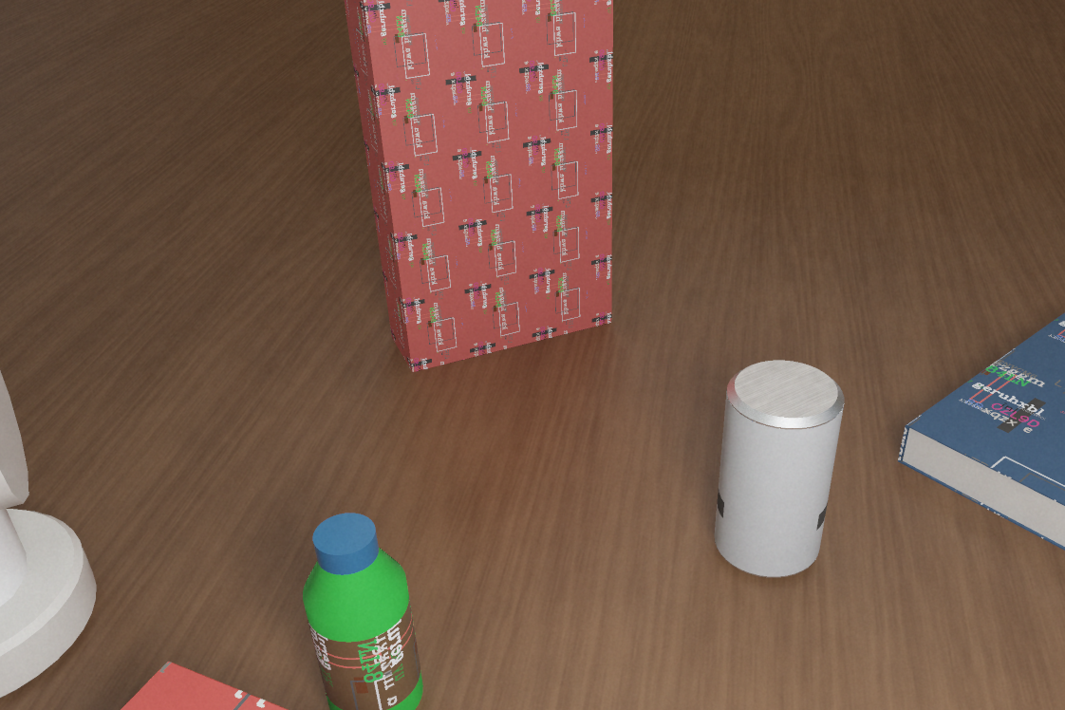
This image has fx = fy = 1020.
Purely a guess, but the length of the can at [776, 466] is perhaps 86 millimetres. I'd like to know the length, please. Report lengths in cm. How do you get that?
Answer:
Distance from the camera ~ 60.6 cm
Edges: (769, 577), (788, 361)
Span in the image = sqrt((788 - 769)**2 + (577 - 361)**2) = 217 px
True span = distance from the camera * span in the image / focal length = 60.6 * 217 / 1020 = 12.9 cm
